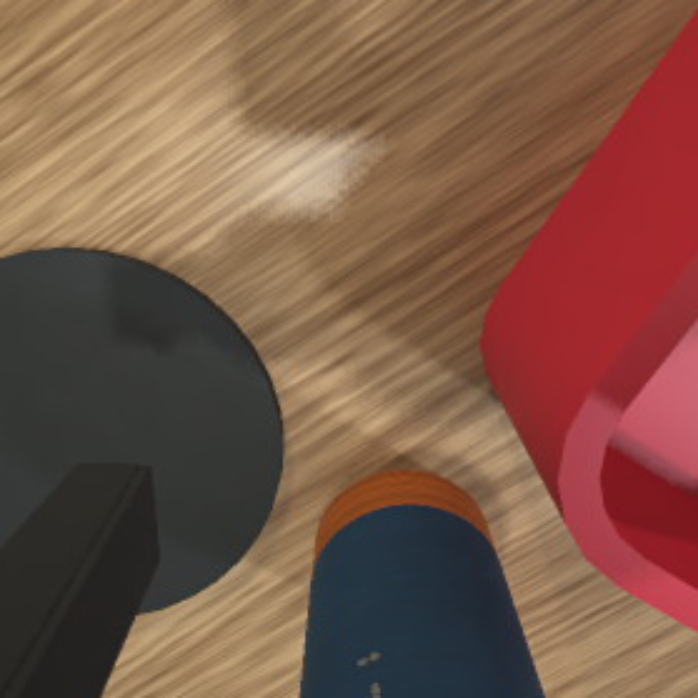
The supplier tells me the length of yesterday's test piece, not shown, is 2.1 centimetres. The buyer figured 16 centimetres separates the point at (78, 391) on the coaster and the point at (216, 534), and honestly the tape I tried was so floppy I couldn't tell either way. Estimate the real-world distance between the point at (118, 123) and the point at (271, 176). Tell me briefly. Straight line: 4 centimetres.
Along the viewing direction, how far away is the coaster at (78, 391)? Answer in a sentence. I'd estimate 15 centimetres.
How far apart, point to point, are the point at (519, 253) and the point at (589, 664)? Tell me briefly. 12 centimetres or so.
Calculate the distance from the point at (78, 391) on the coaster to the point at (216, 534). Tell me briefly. About 5 centimetres apart.
